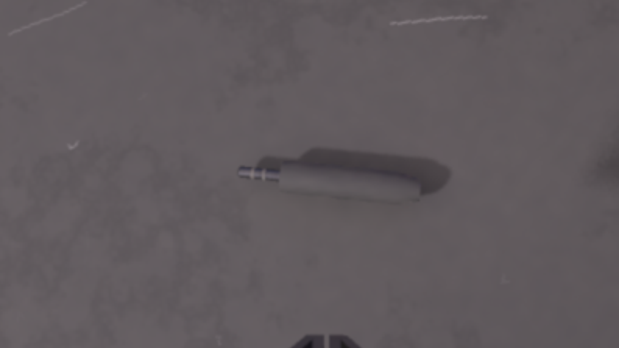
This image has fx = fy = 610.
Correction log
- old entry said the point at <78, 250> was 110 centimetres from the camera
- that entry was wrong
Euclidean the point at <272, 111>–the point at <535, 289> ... 9.6 centimetres
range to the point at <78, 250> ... 19.8 centimetres
